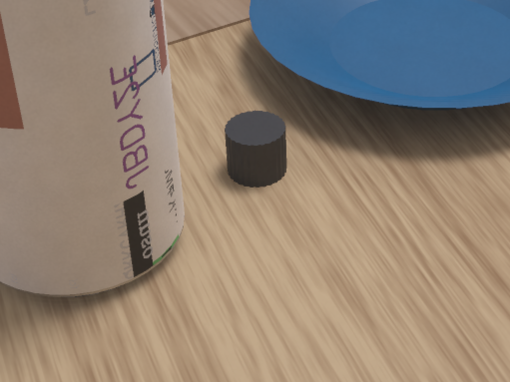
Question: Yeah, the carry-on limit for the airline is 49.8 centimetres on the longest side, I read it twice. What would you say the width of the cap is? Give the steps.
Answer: Distance from the camera ≈ 36.8 cm
Edges: (226, 149), (286, 148)
Apparent span = sqrt((286 - 226)^2 + (149 - 148)^2) = 60 px
Focal length ≈ 1110 px
Actual span = distance from the camera * apparent span / focal length = 36.8 * 60 / 1110 = 2.0 cm
